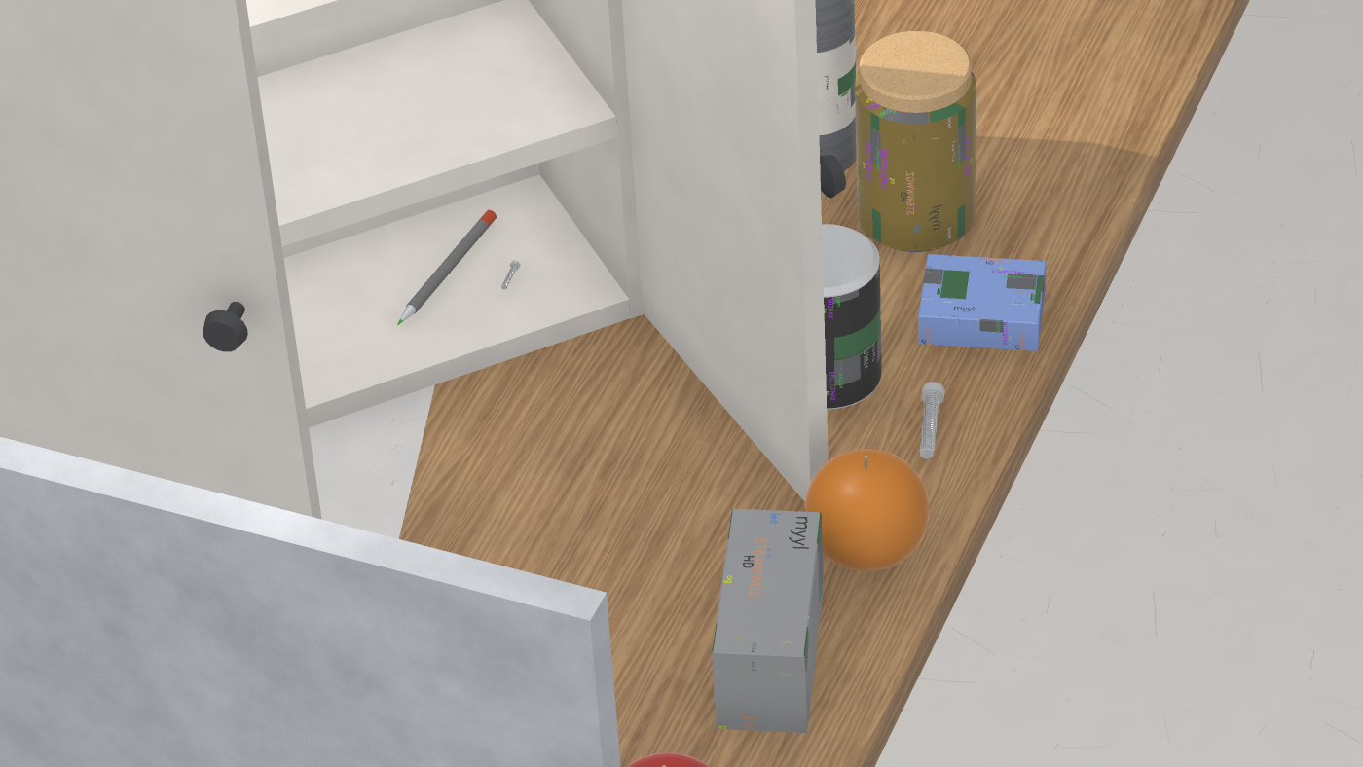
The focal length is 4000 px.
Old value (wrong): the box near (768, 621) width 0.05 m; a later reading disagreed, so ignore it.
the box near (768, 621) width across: 0.06 m.
